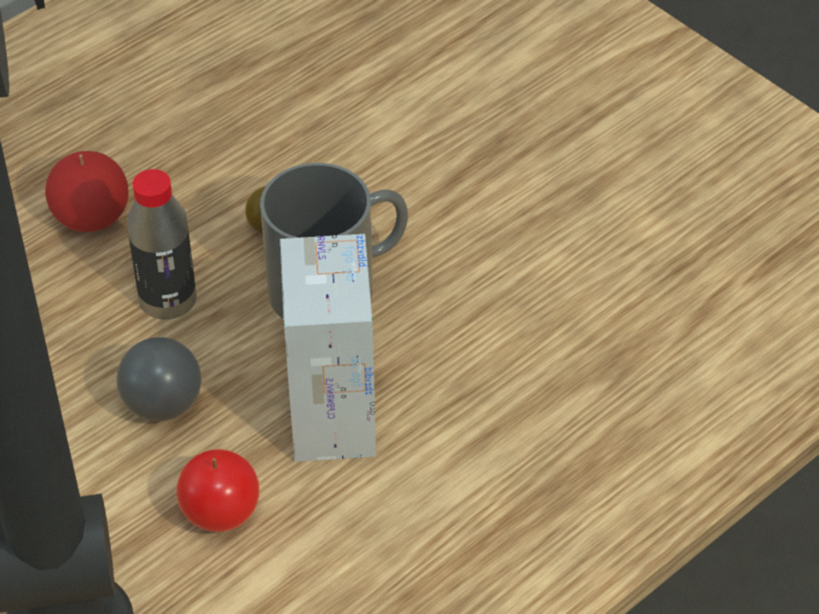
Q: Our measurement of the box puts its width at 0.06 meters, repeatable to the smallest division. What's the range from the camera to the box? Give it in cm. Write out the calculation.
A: Physical span = 6.0 cm (from the question)
Opposite edges: (286, 350), (372, 345)
Span in pixels = √((372 − 286)² + (350 − 345)²) = 86 px
Focal length ≈ 2040 px
Depth = focal length × physical span ÷ span in pixels = 2040 × 6.0 ÷ 86 = 142.3 cm
